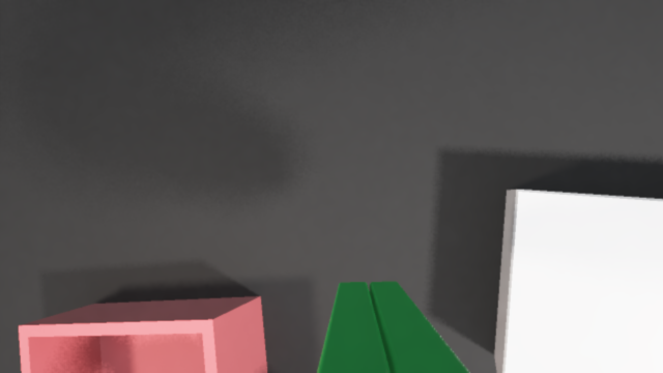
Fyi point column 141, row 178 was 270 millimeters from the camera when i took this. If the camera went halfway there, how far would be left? 135 millimeters
